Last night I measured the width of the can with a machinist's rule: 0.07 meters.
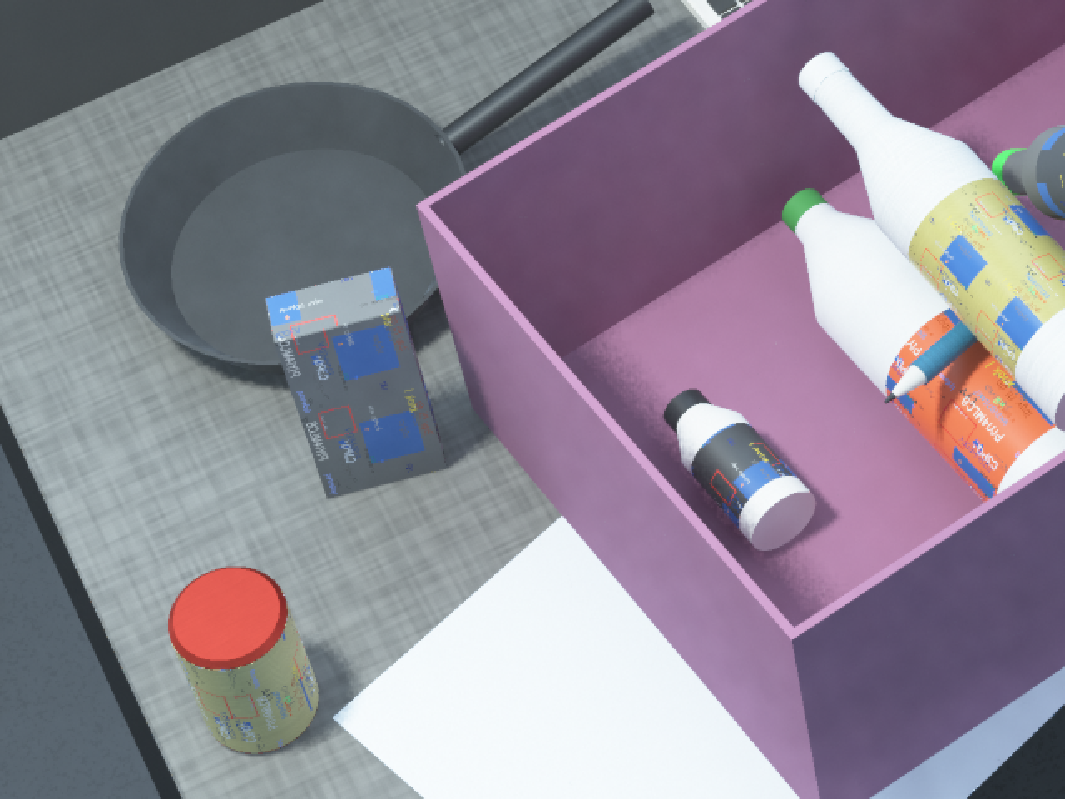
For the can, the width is 0.07 meters.
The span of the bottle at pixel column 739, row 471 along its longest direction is 0.12 meters.
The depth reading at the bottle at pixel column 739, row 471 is 2.4 meters.
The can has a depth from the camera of 2.3 meters.
